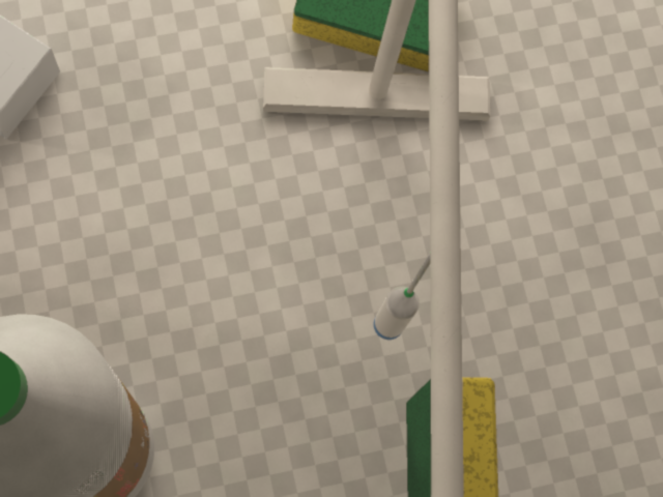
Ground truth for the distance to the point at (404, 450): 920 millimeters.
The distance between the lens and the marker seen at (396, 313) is 770 millimeters.
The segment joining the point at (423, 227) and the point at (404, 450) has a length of 183 millimeters.
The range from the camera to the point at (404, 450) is 920 millimeters.
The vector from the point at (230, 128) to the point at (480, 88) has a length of 212 millimeters.
